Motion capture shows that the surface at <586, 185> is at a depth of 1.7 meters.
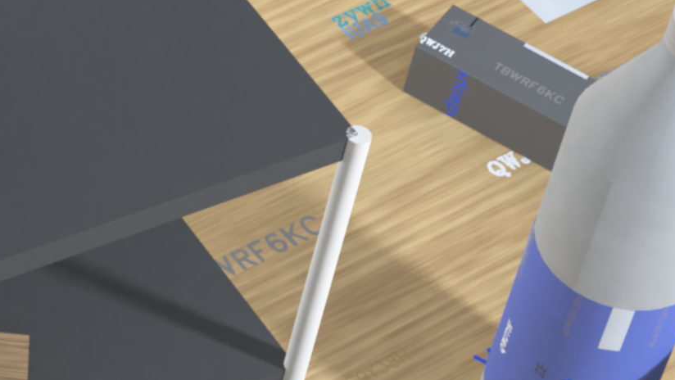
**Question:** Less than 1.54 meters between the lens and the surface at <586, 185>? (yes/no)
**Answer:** No

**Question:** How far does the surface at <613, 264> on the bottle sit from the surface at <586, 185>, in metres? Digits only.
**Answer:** 0.05

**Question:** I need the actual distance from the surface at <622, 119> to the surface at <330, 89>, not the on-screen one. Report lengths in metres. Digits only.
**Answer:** 0.43

